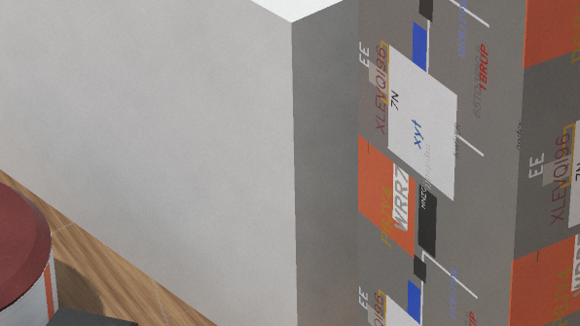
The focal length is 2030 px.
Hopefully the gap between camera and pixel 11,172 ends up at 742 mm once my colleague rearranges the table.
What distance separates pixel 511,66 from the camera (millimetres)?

437 mm.

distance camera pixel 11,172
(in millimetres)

681 mm.

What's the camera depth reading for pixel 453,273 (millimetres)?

487 mm.

